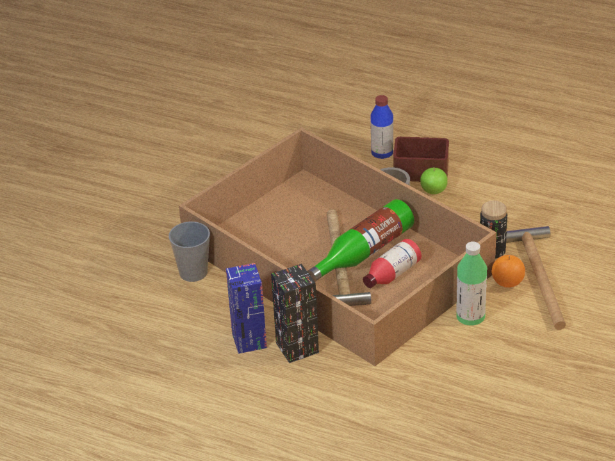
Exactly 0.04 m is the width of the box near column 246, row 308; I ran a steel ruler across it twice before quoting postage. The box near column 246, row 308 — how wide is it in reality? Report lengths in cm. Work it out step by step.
Physical size = 4.0 cm, as given
There's nothing to calculate: the width is 4.0 cm.
